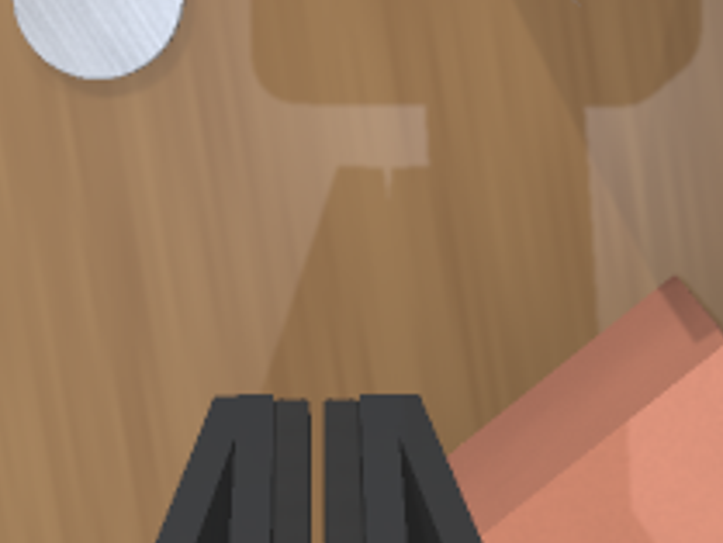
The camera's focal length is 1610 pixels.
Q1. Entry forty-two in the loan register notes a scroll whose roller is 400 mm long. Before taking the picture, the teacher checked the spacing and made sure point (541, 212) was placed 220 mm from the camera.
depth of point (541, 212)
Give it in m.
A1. 0.22

